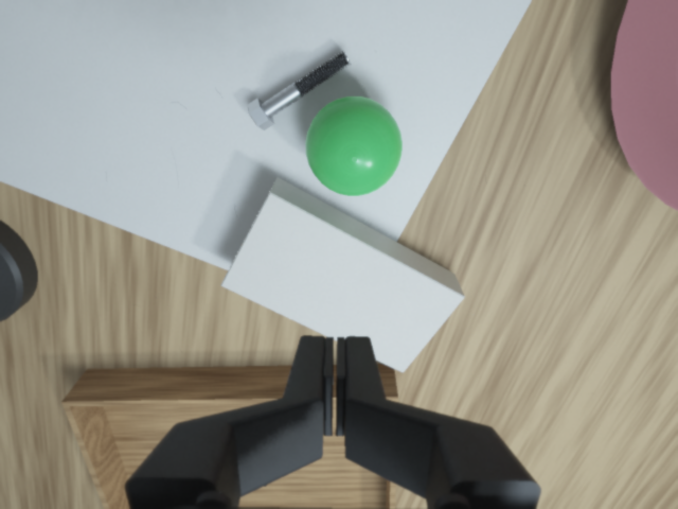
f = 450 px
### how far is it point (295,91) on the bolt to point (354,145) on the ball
60 millimetres

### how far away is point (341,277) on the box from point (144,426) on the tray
247 millimetres

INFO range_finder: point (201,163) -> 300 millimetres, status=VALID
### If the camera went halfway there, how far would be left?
150 millimetres

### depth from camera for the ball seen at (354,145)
237 millimetres

